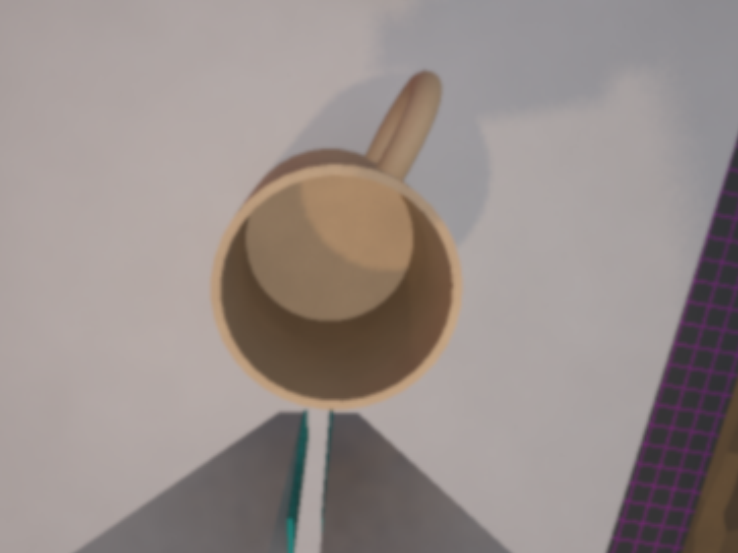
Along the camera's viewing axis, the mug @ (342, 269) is 31.9 centimeters out.
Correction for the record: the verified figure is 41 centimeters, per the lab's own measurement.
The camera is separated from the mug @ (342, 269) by 41 centimeters.
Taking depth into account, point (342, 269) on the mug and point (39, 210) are 16.8 centimeters apart.
